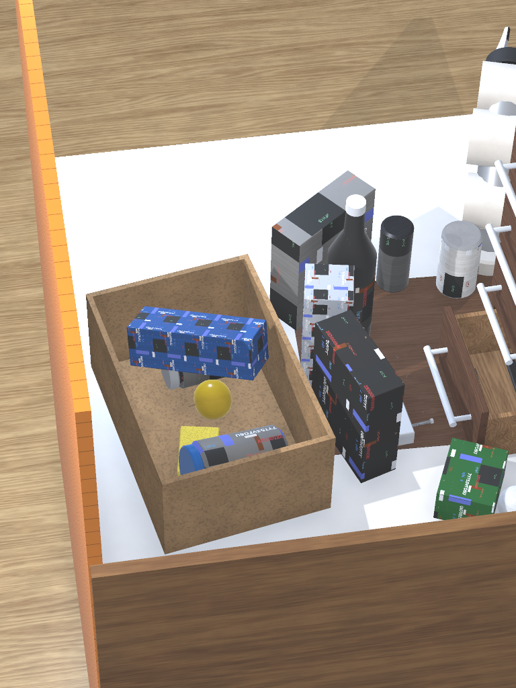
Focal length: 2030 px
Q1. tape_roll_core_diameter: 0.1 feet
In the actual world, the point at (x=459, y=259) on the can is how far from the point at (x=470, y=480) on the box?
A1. It's about 1.4 feet.

